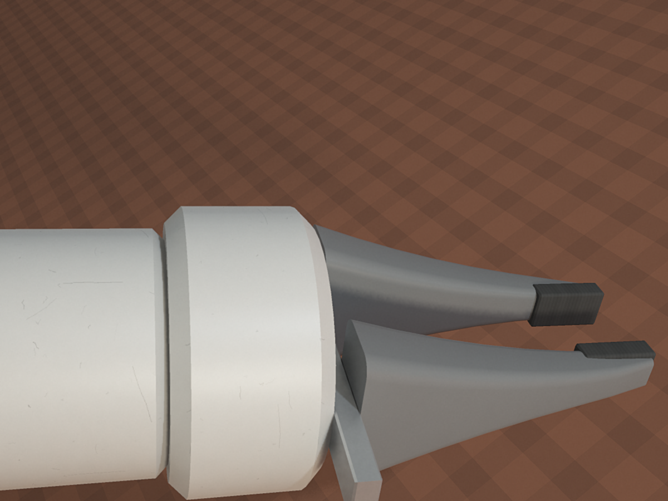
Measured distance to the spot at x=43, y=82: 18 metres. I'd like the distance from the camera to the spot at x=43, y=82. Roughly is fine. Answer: About 0.8 metres, going by the photo. Is 18 metres a typo?
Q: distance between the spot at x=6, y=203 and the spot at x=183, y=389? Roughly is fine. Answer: 0.54 metres.
